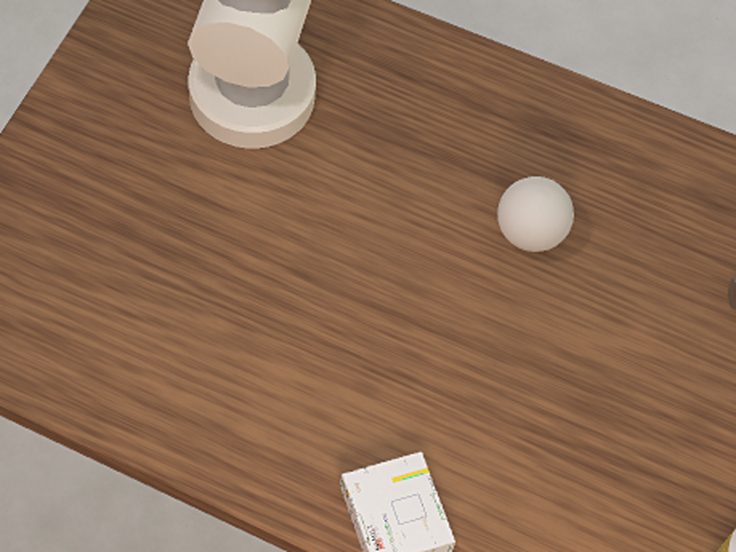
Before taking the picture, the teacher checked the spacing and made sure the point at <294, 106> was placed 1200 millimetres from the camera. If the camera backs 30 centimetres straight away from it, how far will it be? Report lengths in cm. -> 150 centimetres
